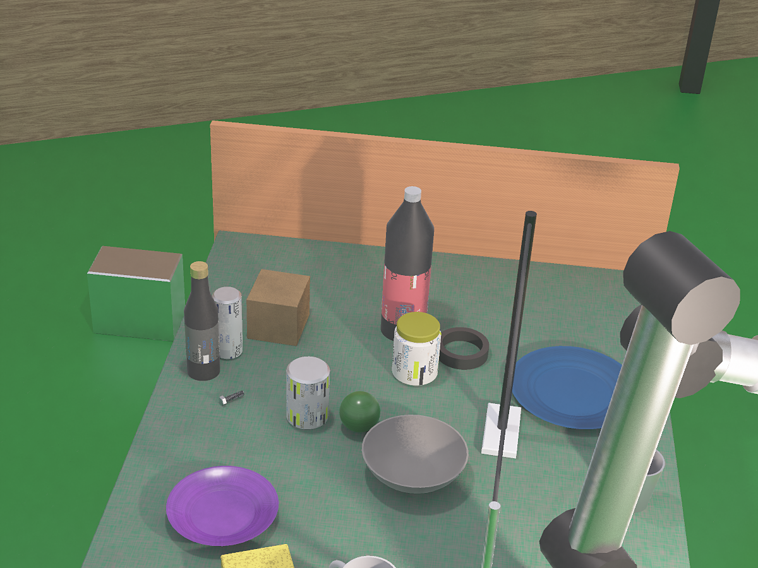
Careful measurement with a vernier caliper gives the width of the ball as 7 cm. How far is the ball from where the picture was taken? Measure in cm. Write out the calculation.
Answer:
Actual span ~ 7.0 cm (given)
Opposite edges: (345, 426), (374, 396)
Span in pixels = sqrt((374 - 345)**2 + (426 - 396)**2) = 42 px
Focal length ~ 1240 px
Depth = focal length * actual span / span in pixels = 1240 * 7.0 / 42 = 206.7 cm
